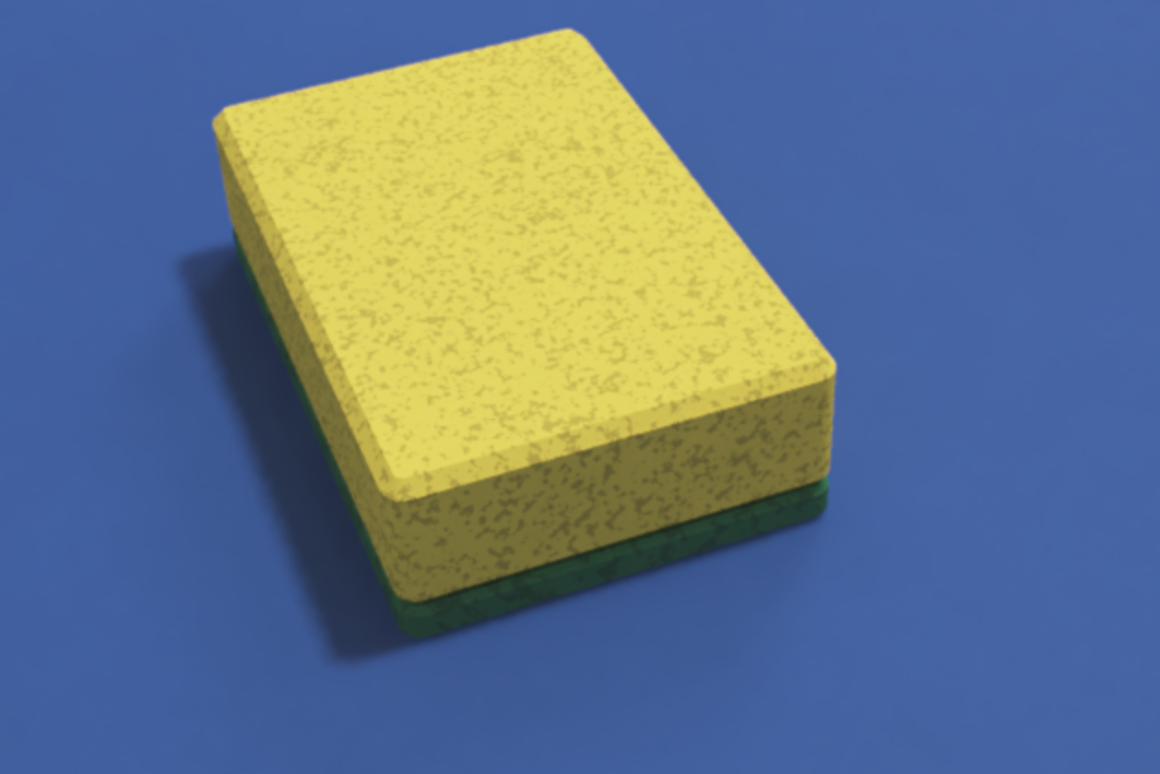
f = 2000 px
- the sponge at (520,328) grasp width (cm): 6.9
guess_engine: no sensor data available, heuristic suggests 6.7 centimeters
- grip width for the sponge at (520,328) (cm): 6.9
